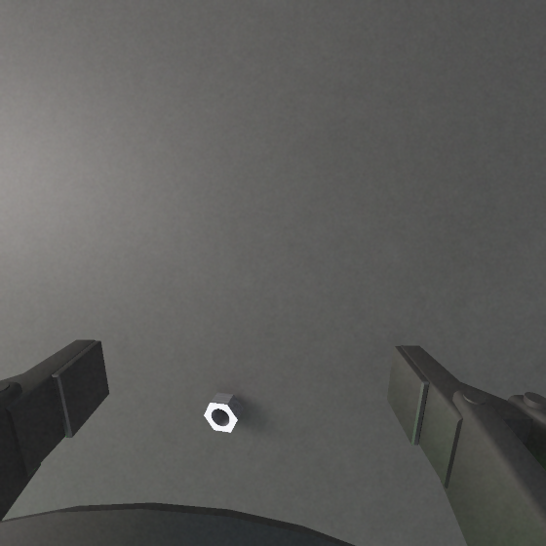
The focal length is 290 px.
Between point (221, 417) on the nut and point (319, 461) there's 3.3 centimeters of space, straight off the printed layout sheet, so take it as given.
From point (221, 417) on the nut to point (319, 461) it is 3.3 centimeters.
